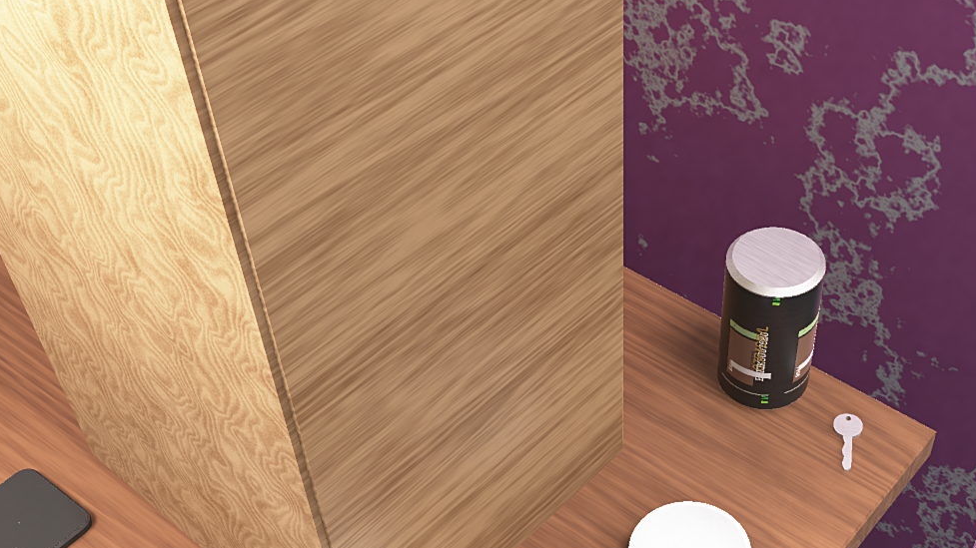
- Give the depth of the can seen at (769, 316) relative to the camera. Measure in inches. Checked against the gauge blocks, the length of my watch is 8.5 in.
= 35.8
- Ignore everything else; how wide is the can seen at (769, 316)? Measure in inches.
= 2.5
